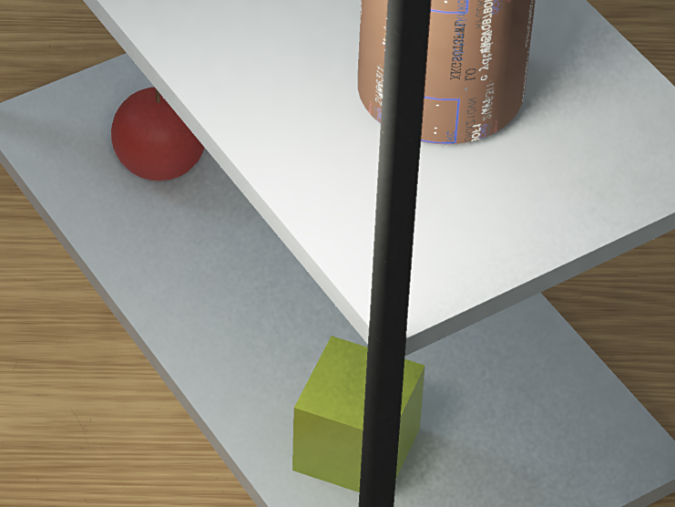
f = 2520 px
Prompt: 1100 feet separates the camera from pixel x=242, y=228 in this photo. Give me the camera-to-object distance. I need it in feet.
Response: 1100 feet can't be right. It looks like about 5 feet.

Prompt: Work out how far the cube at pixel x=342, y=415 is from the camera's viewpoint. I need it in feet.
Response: ~5 feet

